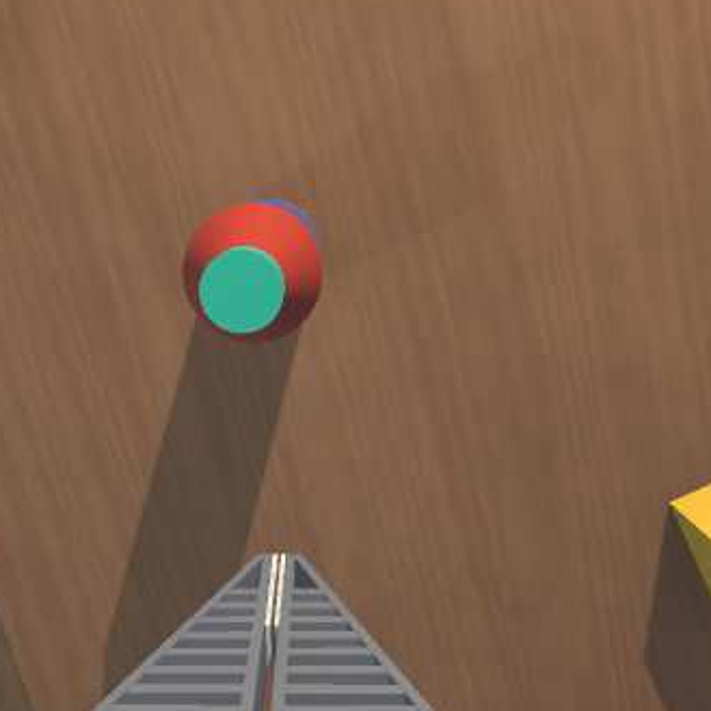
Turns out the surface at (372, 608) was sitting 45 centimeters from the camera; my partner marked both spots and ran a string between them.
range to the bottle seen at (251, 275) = 24.2 centimeters
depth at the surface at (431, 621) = 45.4 centimeters
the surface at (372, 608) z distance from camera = 45 centimeters
